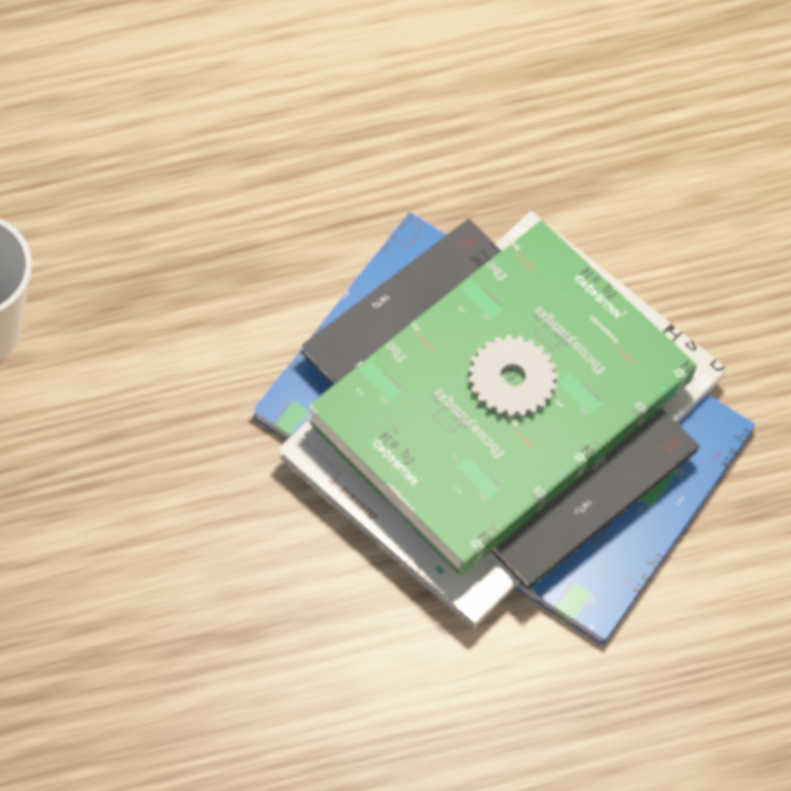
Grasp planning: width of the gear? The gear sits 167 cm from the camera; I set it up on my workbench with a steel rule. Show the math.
Depth = 167.0 cm, as given
Opposite edges: (468, 371), (554, 384)
Size in the image = √((554 − 468)² + (384 − 371)²) = 87 px
Focal length ≈ 2880 px
Actual size = depth × size in the image / focal length = 167.0 × 87 / 2880 = 5.0 cm
